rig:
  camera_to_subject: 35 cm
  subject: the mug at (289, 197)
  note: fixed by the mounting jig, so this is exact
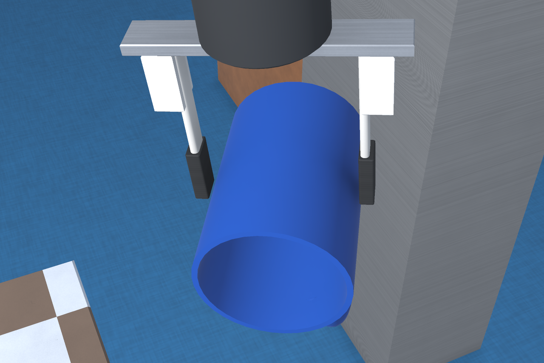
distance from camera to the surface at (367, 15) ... 108 cm
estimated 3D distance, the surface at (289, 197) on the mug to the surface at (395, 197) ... 82.7 cm
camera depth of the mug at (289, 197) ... 35 cm
